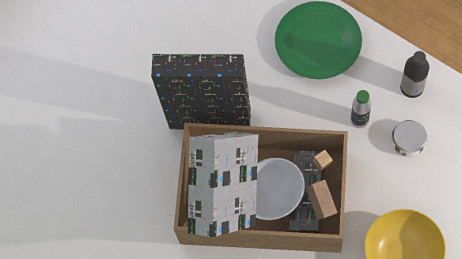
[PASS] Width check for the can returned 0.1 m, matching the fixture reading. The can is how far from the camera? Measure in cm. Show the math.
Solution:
Actual span = 10.0 cm, as given
Edge pixels: (391, 138), (426, 138)
Span in pixels = 426 - 391 = 35 px
Focal length ≈ 960 px
Depth = focal length · actual span / span in pixels = 960 · 10.0 / 35 = 274.3 cm
